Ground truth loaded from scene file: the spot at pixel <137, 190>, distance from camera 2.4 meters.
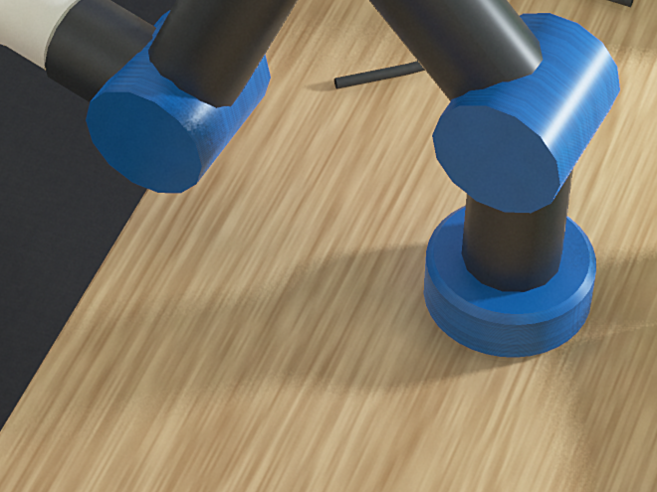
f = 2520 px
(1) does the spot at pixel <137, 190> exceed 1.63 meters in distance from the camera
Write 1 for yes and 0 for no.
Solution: 1
